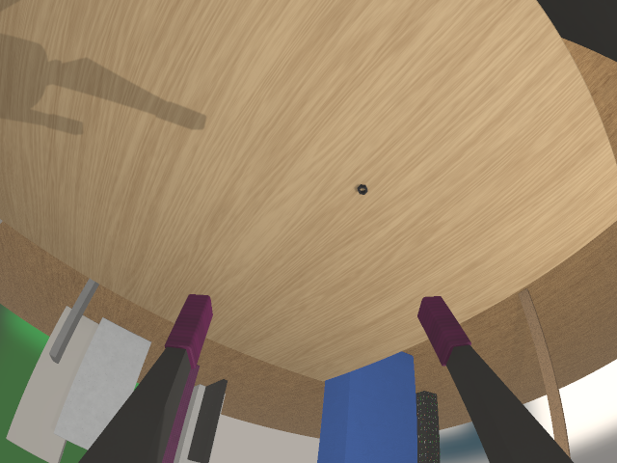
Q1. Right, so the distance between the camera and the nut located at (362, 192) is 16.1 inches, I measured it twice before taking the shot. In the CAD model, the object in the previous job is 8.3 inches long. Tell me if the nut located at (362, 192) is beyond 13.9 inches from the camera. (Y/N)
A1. Y

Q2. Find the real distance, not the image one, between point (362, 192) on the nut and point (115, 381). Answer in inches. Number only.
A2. 123.8

